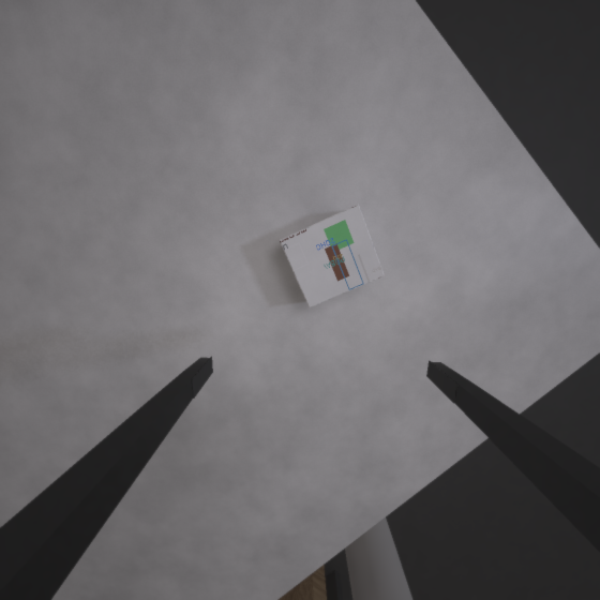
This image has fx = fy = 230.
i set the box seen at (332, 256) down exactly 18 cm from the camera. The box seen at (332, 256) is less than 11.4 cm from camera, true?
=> nope
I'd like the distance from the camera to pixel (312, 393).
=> 23.3 cm
